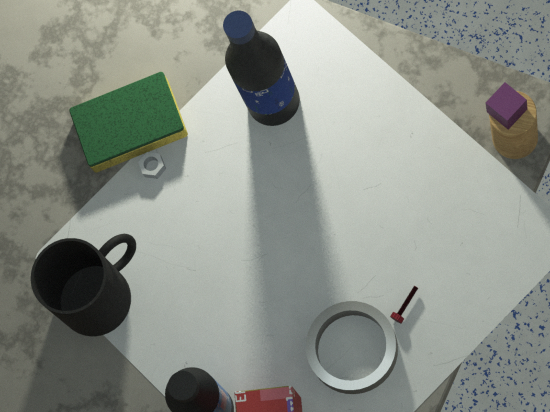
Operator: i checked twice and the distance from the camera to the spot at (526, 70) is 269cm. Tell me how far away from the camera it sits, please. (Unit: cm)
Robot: 269cm
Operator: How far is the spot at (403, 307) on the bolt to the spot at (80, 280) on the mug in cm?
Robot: 33cm
